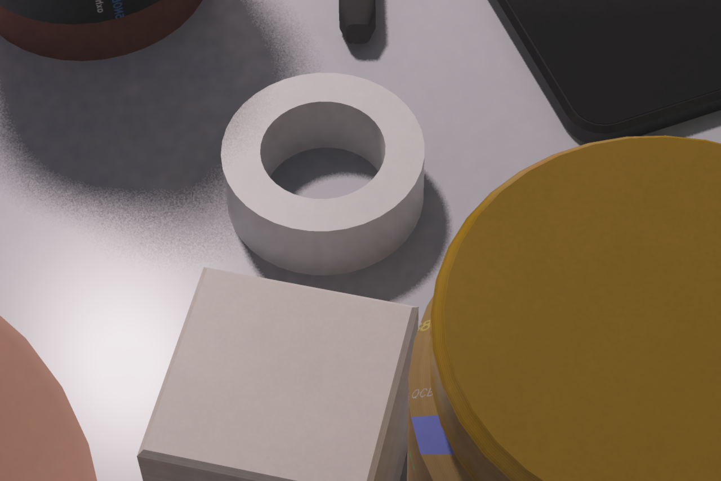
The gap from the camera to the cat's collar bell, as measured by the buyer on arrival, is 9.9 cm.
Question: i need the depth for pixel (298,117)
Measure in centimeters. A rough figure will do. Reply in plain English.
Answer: About 44 cm.

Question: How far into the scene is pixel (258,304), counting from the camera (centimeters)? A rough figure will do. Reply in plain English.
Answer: Depth: 37 cm.

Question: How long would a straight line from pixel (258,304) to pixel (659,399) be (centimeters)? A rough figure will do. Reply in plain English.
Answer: It's about 14 cm.

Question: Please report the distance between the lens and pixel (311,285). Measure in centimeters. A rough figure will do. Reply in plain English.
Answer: That's 43 cm.

